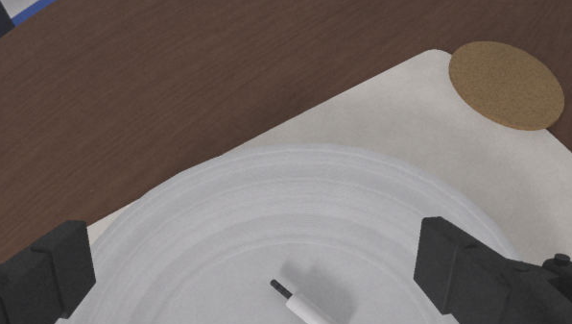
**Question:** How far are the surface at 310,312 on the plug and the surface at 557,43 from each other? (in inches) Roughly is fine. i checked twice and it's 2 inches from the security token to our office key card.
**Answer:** Just about 13 inches.

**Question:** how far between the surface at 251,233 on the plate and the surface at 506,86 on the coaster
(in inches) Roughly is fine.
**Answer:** They're about 9 inches apart.

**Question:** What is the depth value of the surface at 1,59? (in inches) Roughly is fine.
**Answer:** The surface at 1,59 sits about 16 inches away.

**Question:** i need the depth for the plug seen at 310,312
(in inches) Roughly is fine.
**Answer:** I'd say 6 inches.

